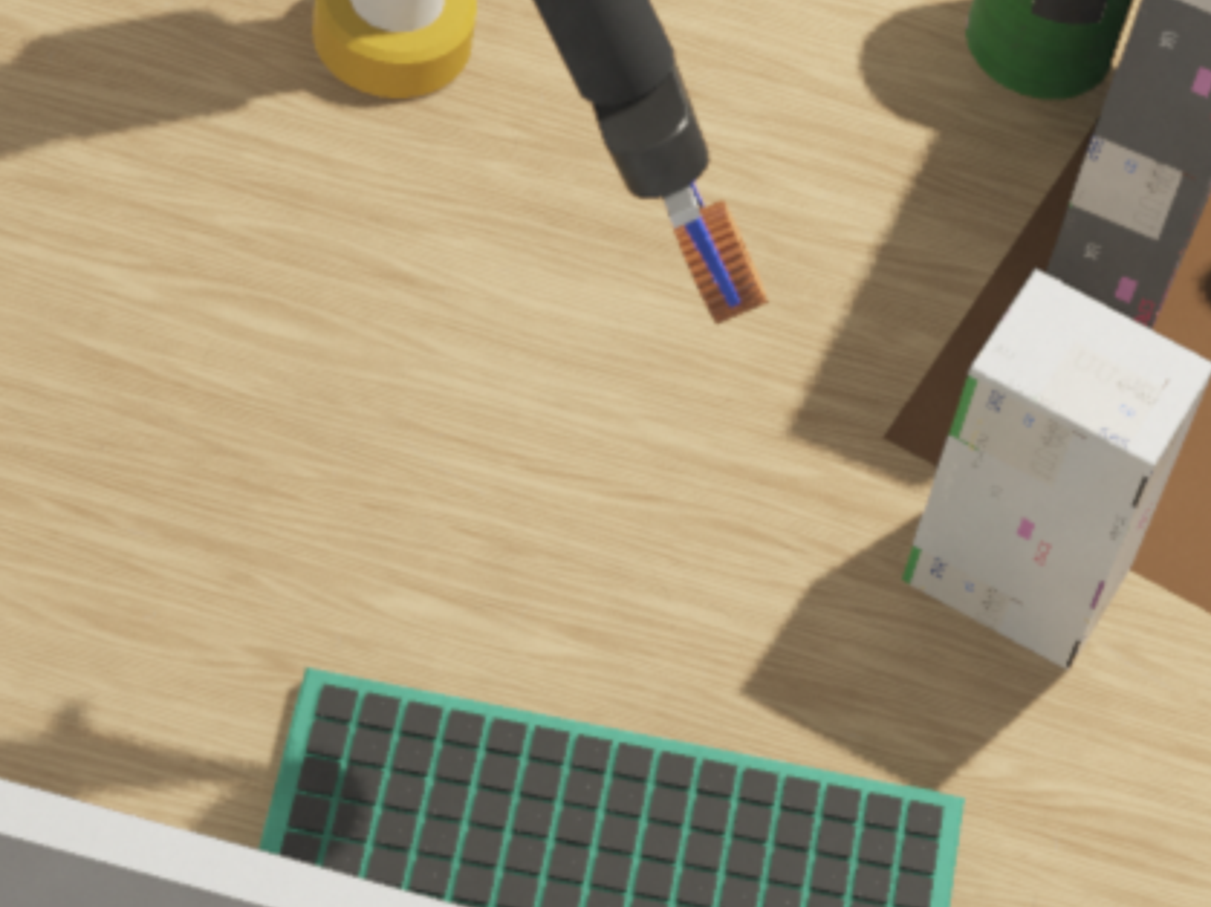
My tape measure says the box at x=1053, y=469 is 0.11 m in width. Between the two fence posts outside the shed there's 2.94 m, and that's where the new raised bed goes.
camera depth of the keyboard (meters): 1.93
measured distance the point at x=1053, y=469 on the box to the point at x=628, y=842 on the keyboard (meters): 0.28
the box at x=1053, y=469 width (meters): 0.11
